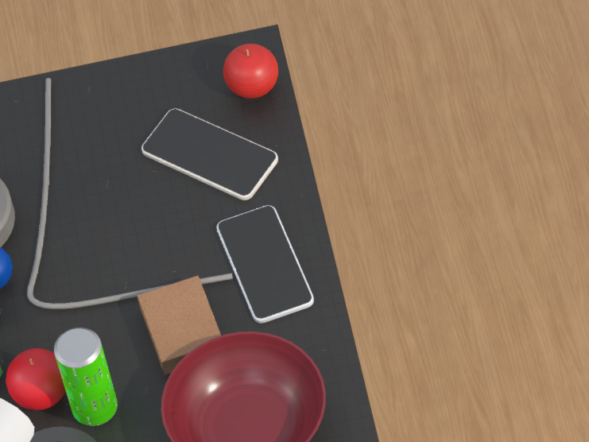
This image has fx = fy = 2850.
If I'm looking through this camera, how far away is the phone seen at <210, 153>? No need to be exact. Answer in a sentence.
The camera is 11 ft from the phone seen at <210, 153>.

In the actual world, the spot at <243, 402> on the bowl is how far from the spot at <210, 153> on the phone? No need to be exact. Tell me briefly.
Roughly 1 ft.

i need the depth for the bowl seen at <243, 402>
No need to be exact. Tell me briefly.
Close to 11 ft.

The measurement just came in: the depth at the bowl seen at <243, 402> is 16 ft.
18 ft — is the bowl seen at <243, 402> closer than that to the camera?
yes

